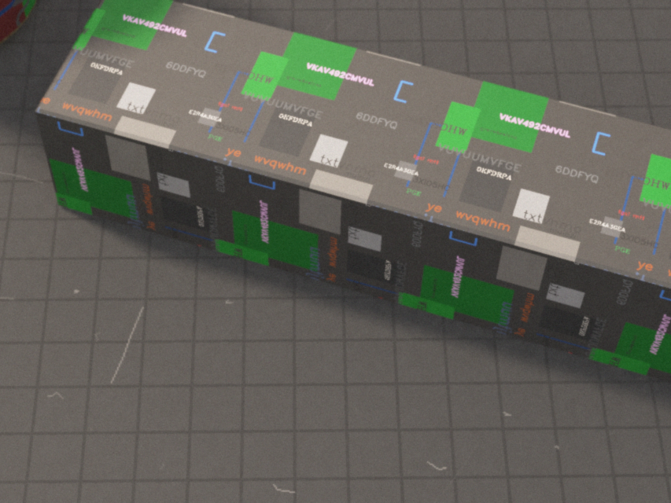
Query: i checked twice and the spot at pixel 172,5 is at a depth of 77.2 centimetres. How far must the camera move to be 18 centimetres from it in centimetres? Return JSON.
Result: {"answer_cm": 59.2}
